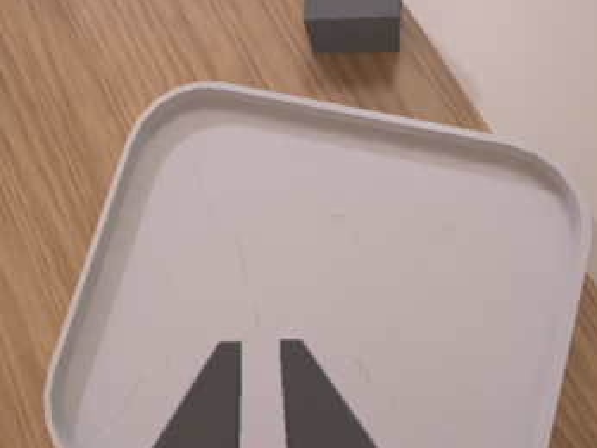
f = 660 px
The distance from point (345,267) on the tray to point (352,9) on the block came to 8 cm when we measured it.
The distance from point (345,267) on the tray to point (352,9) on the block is 8 cm.
